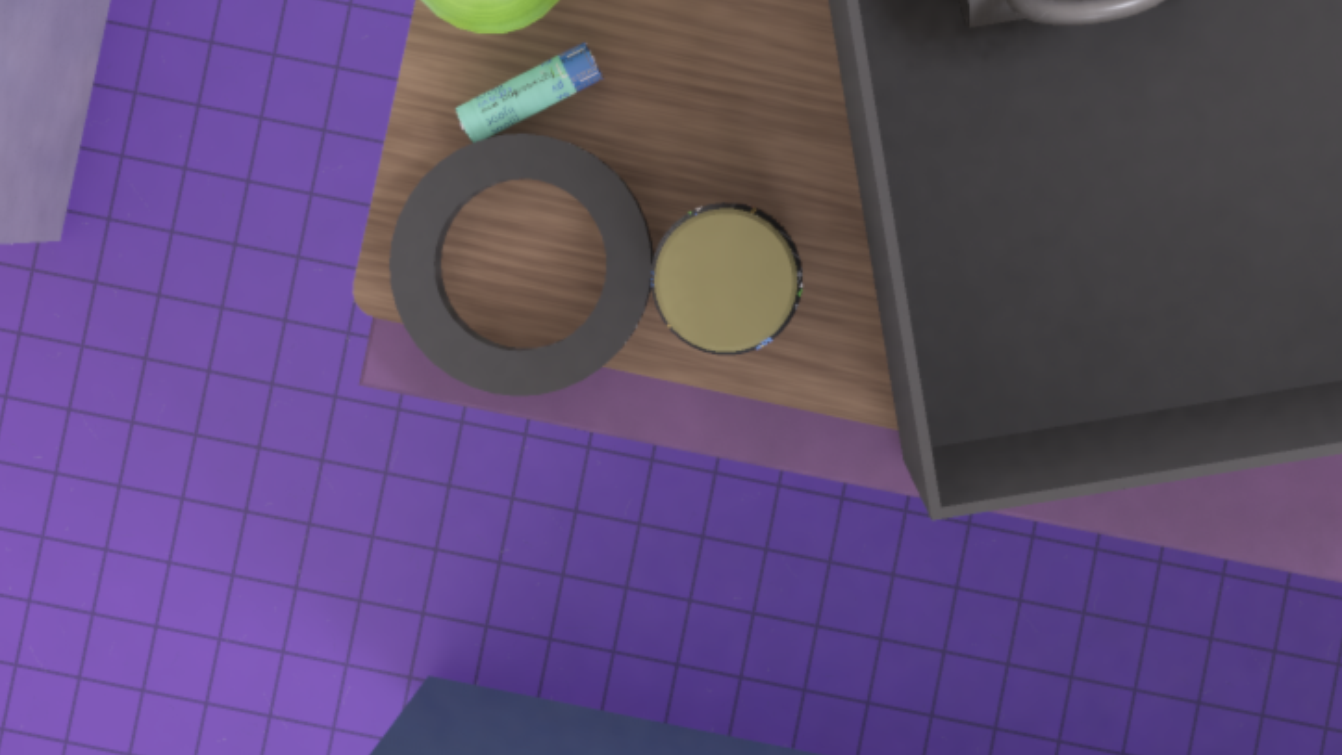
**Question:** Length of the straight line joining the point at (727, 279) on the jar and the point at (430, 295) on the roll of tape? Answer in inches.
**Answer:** approx. 6.3 inches

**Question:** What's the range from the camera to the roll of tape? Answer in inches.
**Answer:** approx. 44.9 inches

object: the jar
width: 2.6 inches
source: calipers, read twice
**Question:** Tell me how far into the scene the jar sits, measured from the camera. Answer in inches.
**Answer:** approx. 44.9 inches

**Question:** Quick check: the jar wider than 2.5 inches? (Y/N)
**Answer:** Y

